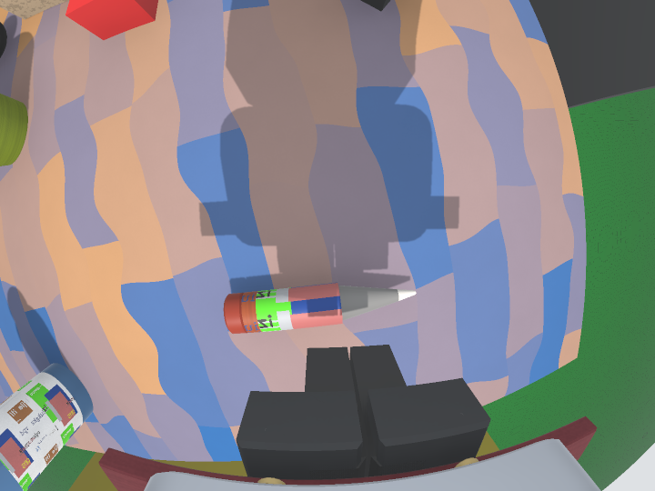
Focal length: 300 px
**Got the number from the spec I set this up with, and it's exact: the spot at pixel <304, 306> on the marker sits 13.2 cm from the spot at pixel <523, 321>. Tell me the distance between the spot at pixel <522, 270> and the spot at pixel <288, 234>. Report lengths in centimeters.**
12.9 cm.

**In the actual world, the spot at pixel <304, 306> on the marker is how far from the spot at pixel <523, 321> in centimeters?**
13.2 cm.

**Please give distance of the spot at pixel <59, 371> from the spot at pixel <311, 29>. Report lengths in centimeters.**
26.5 cm.

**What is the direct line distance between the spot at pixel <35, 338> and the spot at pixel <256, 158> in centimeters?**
21.6 cm.

